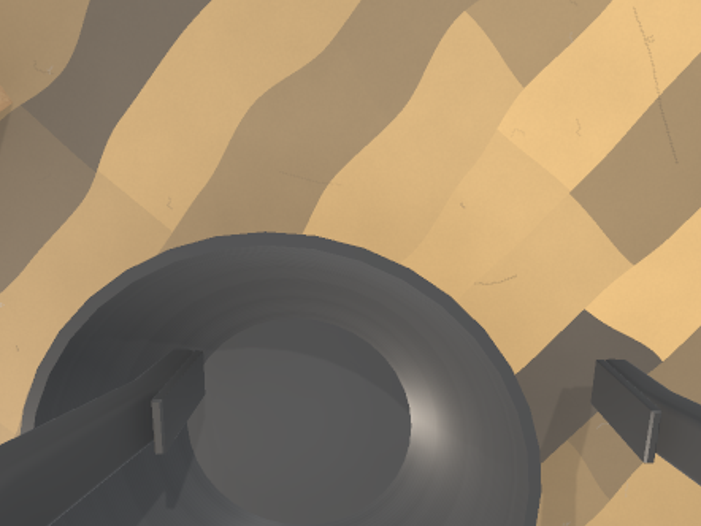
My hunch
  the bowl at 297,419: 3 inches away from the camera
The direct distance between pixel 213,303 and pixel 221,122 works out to 2 inches.
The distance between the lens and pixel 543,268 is 5.9 inches.
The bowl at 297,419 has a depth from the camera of 6.3 inches.
